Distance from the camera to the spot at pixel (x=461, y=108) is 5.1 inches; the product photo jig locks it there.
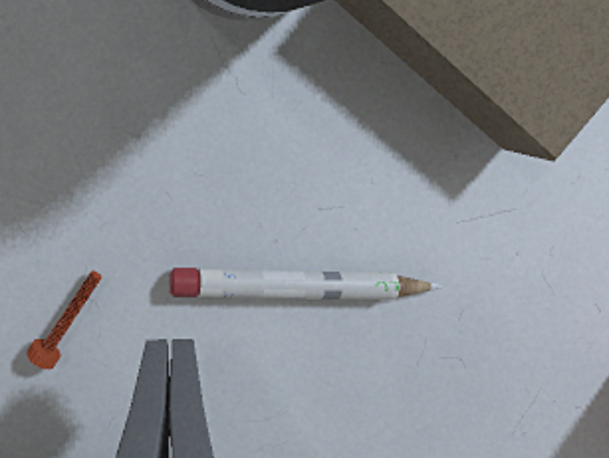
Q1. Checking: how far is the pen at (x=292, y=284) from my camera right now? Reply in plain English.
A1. 5 inches from the camera.

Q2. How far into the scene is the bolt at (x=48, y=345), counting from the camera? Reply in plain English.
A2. 4.6 inches from the camera.

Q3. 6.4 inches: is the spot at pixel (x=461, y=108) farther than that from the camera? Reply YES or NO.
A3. NO

